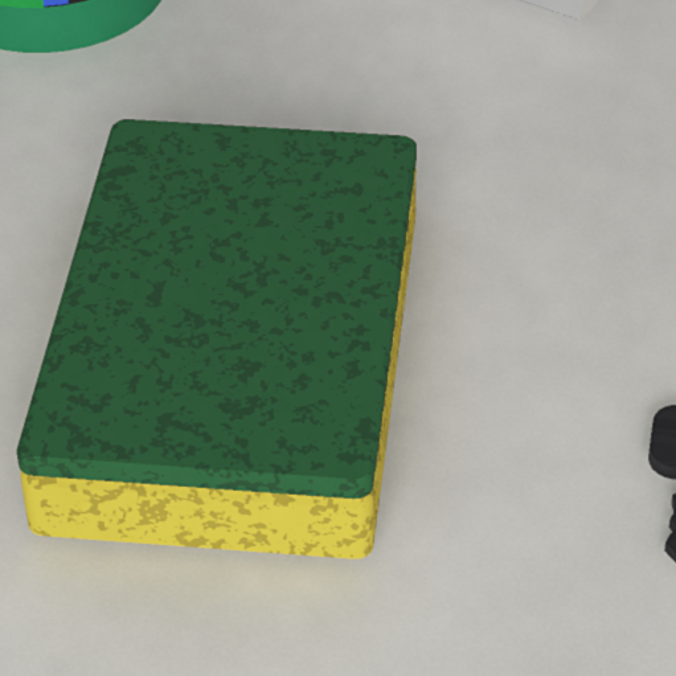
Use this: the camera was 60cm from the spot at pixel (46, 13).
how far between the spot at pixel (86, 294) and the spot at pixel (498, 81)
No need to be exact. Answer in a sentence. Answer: The distance from the spot at pixel (86, 294) to the spot at pixel (498, 81) is 15cm.
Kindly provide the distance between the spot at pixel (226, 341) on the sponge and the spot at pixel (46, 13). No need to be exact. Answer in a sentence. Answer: A string stretched from the spot at pixel (226, 341) on the sponge to the spot at pixel (46, 13) would measure 15cm.
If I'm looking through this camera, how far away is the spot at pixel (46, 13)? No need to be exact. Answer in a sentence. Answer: Relative to the camera, the spot at pixel (46, 13) sits at a depth of 60cm.
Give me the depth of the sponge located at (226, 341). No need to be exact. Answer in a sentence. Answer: The distance between the lens and the sponge located at (226, 341) is 49cm.
